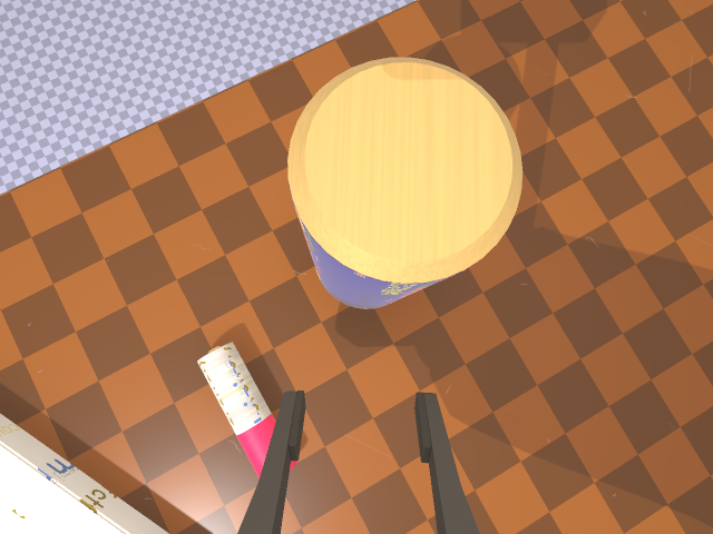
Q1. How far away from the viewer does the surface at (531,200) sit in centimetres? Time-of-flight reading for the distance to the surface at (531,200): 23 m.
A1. That 23 m doesn't fit this picture. I'd estimate 23.2 cm.

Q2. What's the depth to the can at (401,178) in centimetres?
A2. 9 cm or so.

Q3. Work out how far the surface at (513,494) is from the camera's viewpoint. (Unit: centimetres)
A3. About 21 cm.

